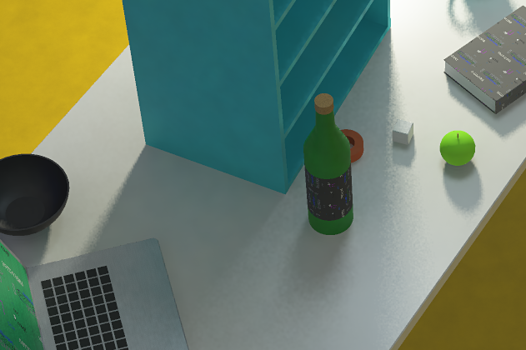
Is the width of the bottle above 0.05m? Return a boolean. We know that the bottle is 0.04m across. false
